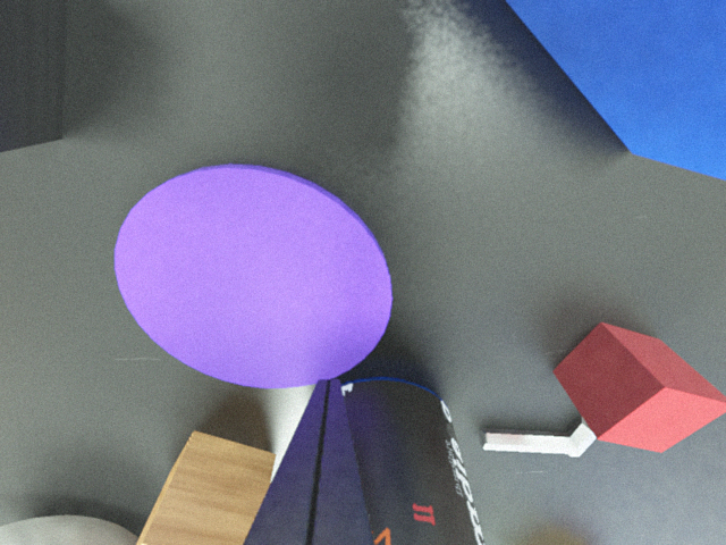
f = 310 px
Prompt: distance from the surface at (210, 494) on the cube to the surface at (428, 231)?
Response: 143 mm

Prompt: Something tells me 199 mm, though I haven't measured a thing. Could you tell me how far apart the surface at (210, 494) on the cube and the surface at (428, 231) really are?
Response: 143 mm

